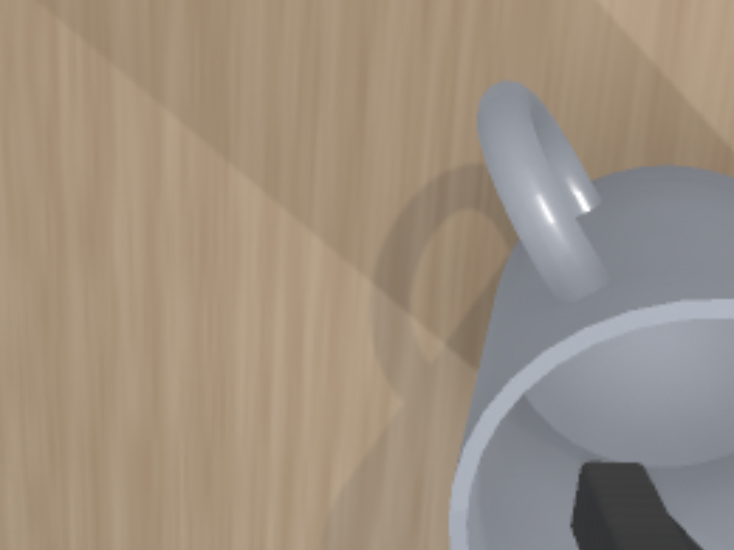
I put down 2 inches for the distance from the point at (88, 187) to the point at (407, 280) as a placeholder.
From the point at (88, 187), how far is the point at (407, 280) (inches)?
3.7
